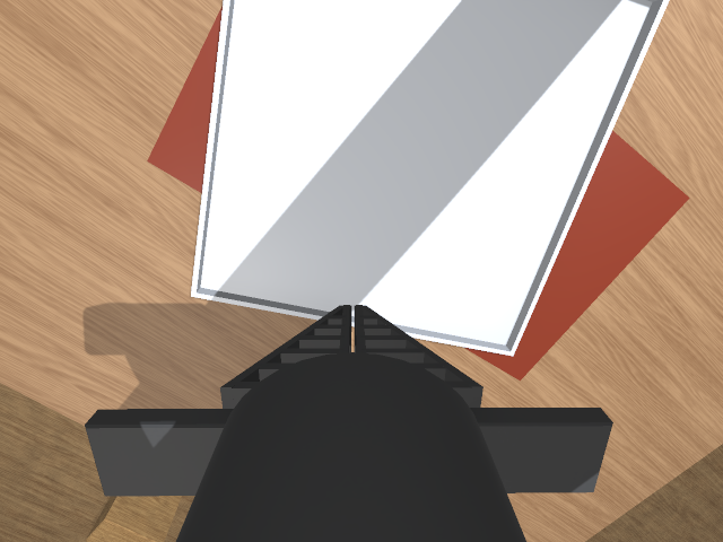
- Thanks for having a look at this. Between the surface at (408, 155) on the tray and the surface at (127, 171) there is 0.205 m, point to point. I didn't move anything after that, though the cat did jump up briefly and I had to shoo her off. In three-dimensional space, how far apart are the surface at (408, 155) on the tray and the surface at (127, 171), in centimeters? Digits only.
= 20.5
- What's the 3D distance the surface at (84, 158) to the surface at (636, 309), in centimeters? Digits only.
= 46.7
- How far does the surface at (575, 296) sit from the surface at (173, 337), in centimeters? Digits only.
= 35
